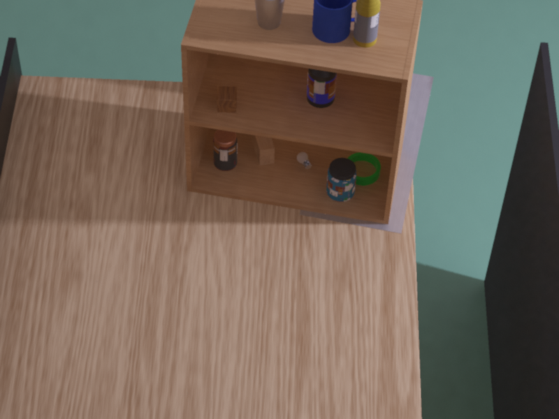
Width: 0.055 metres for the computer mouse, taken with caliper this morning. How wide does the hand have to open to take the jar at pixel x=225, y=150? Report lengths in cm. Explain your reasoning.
Distance: about 362.8 cm
Endpoints: (213, 150), (237, 150)
Span in pixels = 237 - 213 = 24 px
Focal length: about 1410 px
True span = distance * span in pixels / focal length = 362.8 * 24 / 1410 = 6.2 cm
